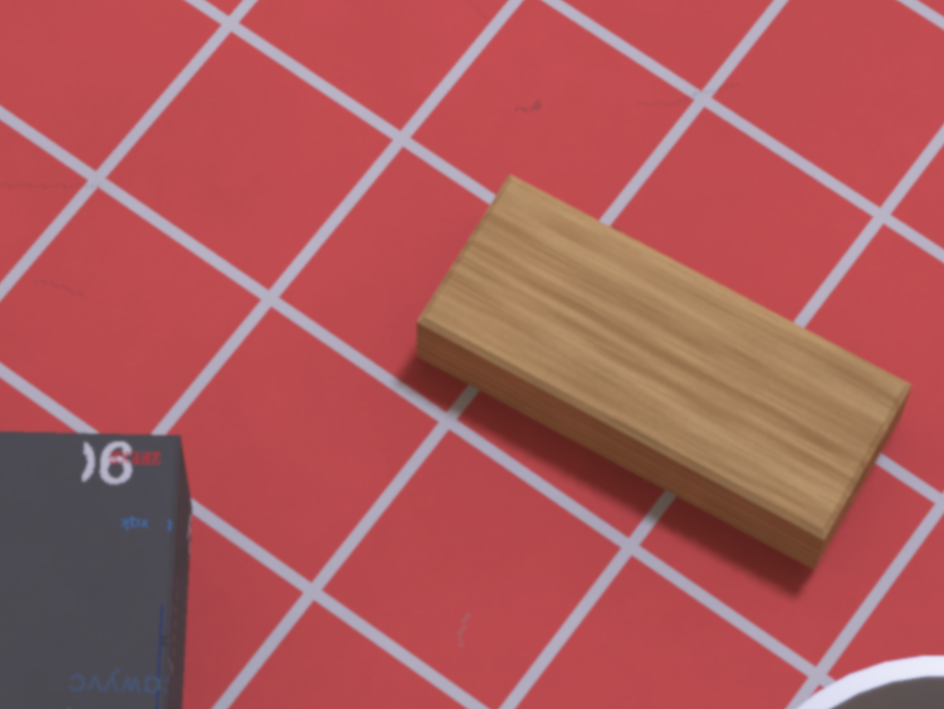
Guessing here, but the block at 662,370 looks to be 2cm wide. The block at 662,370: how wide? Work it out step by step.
Distance ≈ 65.0 cm
Endpoints: (610, 460), (708, 277)
Size in the image = √((708 - 610)² + (460 - 277)²) = 208 px
Focal length ≈ 3600 px
Physical size = distance × size in the image / focal length = 65.0 × 208 / 3600 = 3.8 cm
